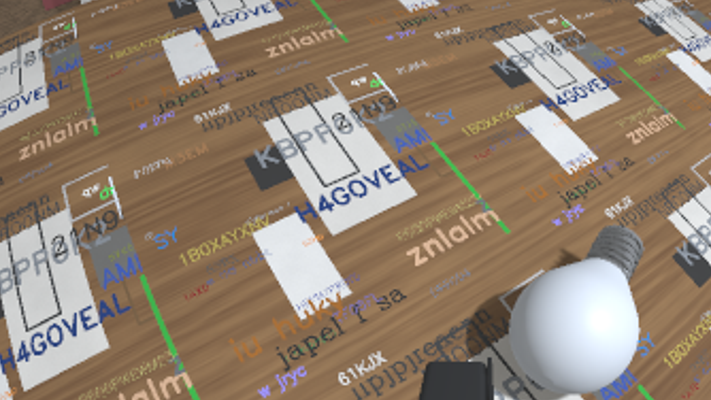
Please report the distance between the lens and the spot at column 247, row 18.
388 mm
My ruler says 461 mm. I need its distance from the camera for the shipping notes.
461 mm
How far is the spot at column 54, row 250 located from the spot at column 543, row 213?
333 mm
